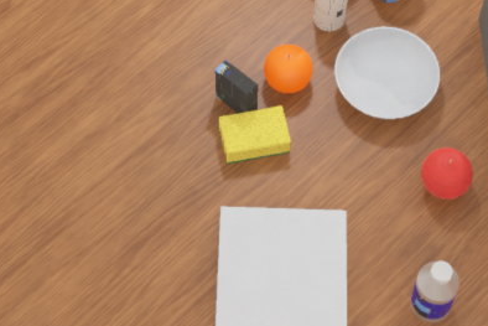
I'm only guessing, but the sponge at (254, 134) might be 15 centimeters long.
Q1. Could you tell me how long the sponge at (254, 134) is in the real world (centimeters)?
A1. about 10 cm

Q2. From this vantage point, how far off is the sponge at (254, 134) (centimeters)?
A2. about 212 cm

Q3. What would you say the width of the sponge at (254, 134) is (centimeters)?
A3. about 7 cm

